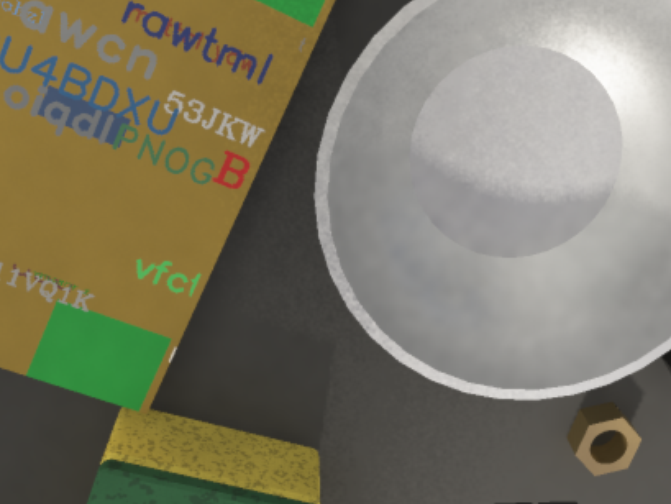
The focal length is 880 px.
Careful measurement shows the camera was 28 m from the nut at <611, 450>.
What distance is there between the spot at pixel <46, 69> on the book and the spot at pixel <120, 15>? approx 2.2 centimetres
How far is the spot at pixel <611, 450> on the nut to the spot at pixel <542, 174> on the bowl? ~9.8 centimetres
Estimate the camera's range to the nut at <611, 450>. Roughly 27.8 centimetres. The 28 m figure must have the wrong number or unit.
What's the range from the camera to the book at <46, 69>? I'd estimate 22.5 centimetres.
